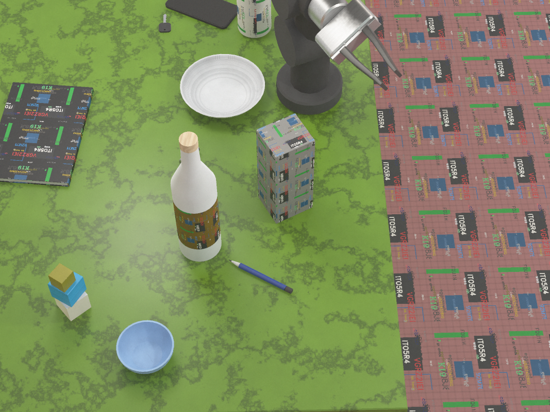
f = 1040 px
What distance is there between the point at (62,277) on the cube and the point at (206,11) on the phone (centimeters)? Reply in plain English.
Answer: The 3D distance between the point at (62,277) on the cube and the point at (206,11) on the phone comes to 76 centimetres.
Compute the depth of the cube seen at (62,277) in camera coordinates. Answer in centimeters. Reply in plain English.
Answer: Relative to the camera, the cube seen at (62,277) sits at a depth of 170 centimetres.
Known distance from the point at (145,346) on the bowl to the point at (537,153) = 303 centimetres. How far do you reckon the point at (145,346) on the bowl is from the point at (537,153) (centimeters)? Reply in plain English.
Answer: Measured in 3D, the distance from the point at (145,346) on the bowl to the point at (537,153) is 303 centimetres.
